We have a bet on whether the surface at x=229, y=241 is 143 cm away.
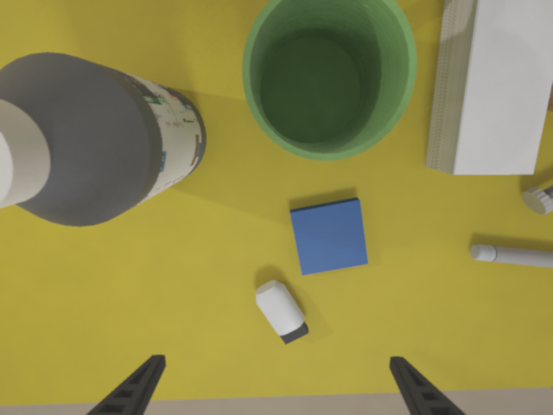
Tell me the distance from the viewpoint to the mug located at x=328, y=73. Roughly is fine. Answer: Approximately 19 cm
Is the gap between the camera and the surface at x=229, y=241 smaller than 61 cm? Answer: Yep
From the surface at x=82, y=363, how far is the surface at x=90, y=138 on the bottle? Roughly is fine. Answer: Approximately 24 cm
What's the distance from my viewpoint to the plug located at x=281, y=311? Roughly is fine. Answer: Approximately 22 cm
